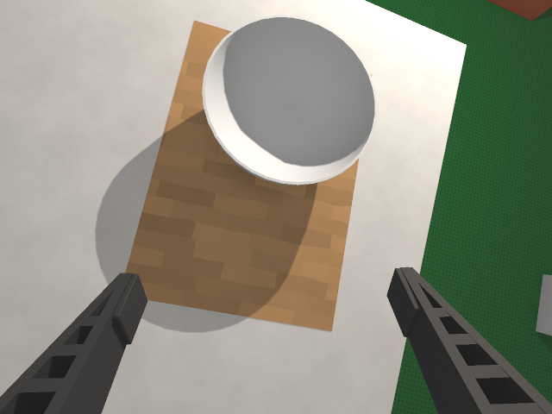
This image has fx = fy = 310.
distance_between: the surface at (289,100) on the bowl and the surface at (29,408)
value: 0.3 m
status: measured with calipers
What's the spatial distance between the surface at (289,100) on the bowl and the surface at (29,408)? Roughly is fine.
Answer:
It comes to 0.3 m.
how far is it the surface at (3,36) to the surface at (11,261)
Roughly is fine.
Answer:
I get 0.2 m.
